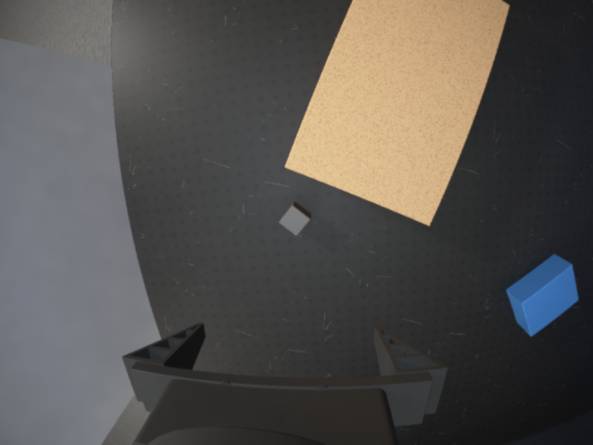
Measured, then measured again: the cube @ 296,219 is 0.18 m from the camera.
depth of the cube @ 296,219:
0.18 m
